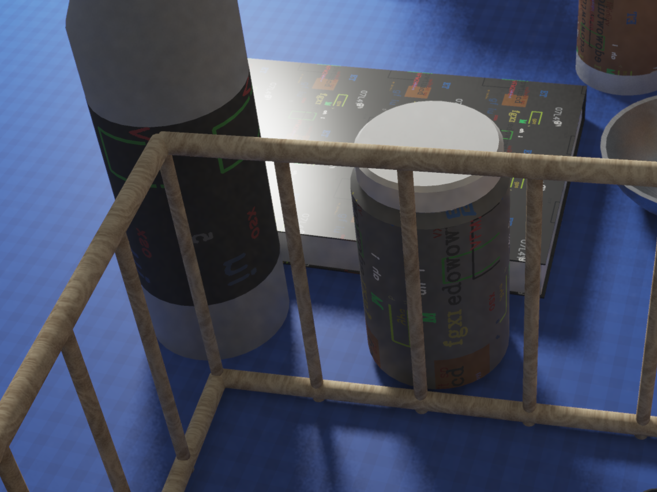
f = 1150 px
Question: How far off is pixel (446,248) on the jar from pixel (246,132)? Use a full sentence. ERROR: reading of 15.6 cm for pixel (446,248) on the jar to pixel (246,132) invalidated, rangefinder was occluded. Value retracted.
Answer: The Euclidean distance from pixel (446,248) on the jar to pixel (246,132) measures 10.8 cm.

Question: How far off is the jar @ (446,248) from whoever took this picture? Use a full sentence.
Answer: In camera coordinates, the jar @ (446,248) has a depth of 49.9 cm.

